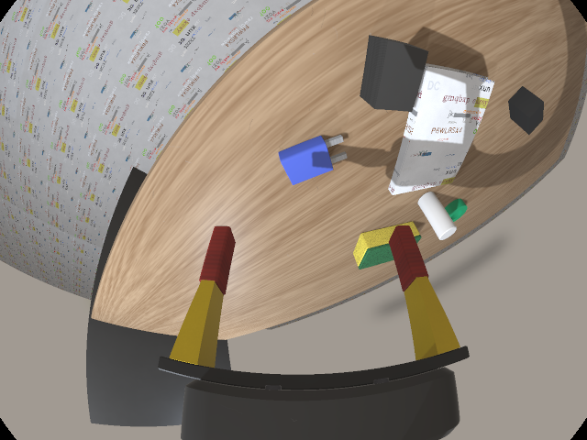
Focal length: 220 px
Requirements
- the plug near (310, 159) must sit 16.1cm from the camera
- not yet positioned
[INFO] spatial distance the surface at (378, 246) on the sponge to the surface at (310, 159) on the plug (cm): 21.9
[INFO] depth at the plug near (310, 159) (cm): 19.9
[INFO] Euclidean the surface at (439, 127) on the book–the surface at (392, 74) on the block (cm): 11.2
